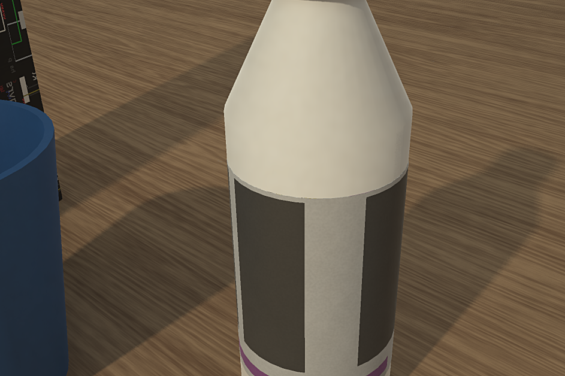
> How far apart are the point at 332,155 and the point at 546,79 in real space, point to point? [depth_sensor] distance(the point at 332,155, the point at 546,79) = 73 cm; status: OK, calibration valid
73 cm
